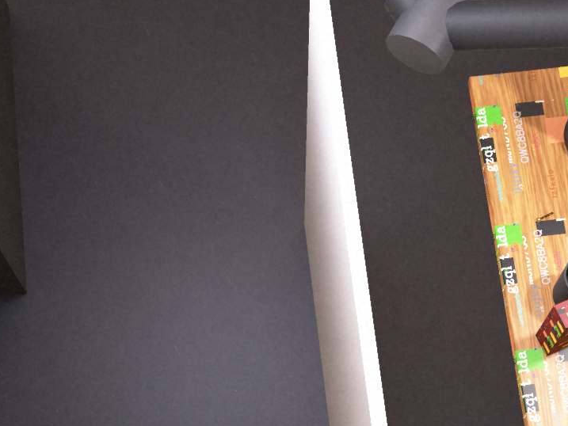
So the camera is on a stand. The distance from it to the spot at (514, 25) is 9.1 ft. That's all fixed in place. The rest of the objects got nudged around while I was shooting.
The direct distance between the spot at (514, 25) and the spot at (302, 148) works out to 5 ft.
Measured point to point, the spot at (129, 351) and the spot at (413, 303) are 2.6 ft apart.
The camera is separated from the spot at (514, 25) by 9.1 ft.
